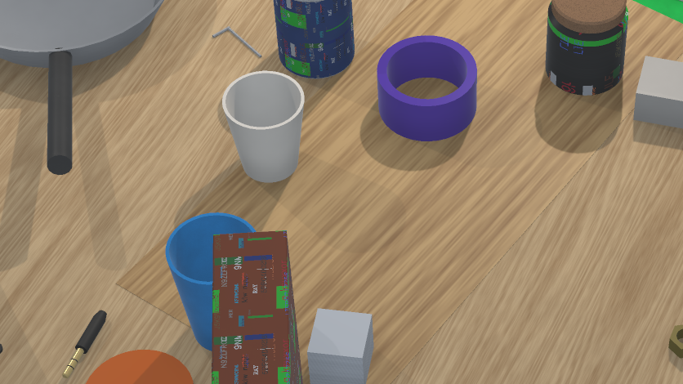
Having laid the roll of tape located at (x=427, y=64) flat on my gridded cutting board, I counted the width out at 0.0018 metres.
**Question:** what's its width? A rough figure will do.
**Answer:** Roughly 0.1 metres. The 0.0018 metres figure must have the wrong number or unit.

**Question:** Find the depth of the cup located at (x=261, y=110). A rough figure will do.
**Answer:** 1.8 metres

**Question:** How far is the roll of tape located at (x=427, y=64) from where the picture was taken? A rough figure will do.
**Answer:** 1.8 metres

